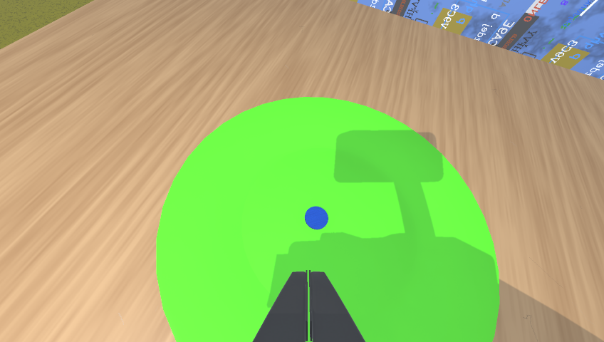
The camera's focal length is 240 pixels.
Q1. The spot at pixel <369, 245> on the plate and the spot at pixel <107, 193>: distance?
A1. 207 mm

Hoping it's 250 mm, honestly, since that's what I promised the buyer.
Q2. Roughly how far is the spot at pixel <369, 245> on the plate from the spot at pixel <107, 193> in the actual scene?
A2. 207 mm

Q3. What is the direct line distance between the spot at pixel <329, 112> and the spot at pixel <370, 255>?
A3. 137 mm

